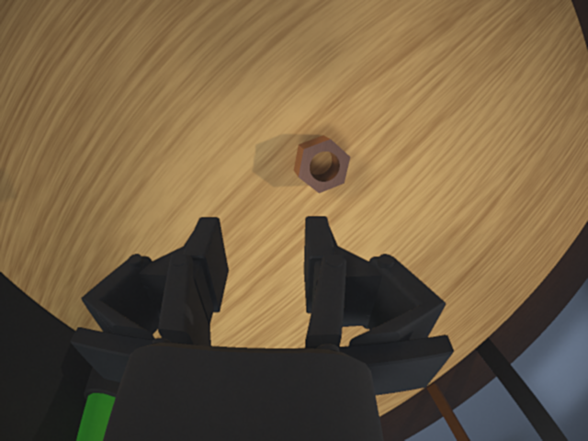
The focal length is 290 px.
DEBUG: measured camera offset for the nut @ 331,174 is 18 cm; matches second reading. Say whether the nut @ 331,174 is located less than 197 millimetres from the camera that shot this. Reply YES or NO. YES
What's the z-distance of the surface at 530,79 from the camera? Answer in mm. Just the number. 182
